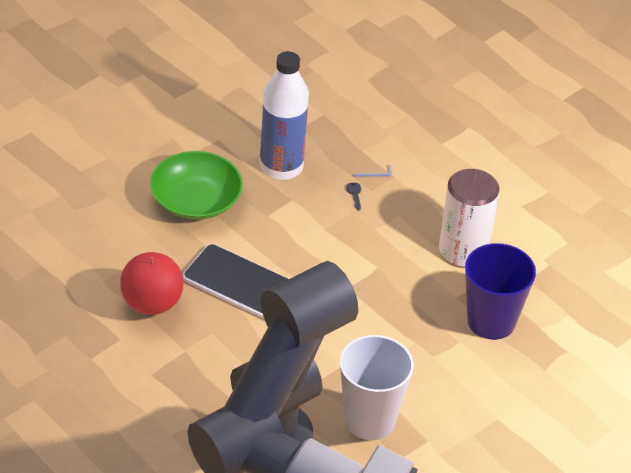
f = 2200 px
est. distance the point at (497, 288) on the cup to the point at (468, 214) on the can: 0.1 m
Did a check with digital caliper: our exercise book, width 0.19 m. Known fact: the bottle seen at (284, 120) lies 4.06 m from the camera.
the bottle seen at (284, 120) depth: 4.06 m
